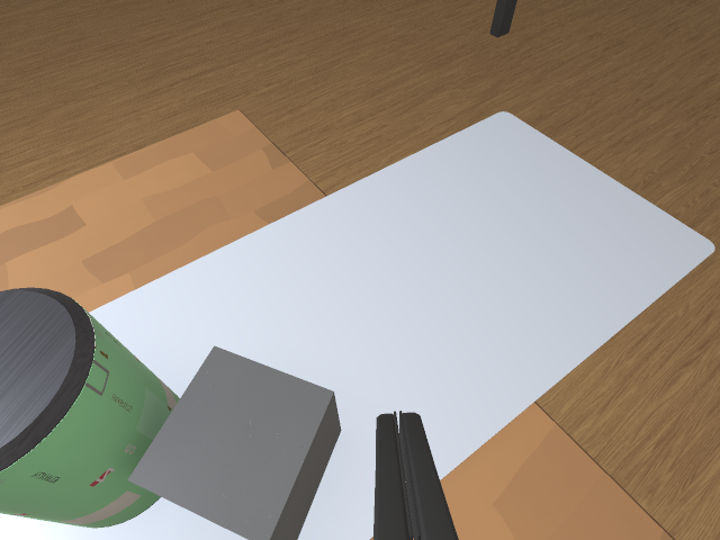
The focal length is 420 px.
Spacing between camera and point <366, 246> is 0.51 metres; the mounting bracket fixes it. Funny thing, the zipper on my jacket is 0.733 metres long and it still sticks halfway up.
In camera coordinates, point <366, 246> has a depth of 0.51 metres.
